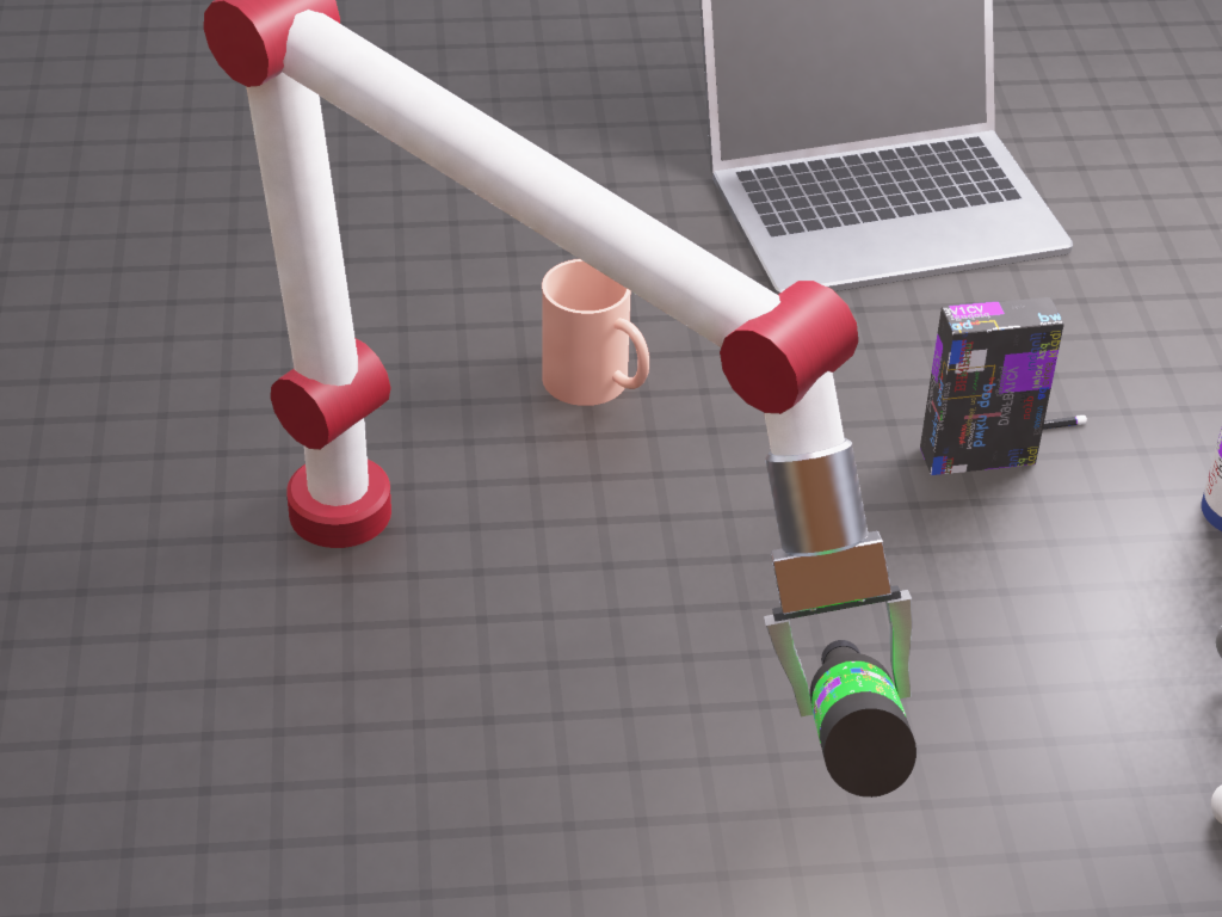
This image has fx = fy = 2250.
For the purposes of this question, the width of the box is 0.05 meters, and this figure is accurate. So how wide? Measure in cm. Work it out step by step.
Actual span = 5.0 cm (your figure)
So the width is 5.0 cm.
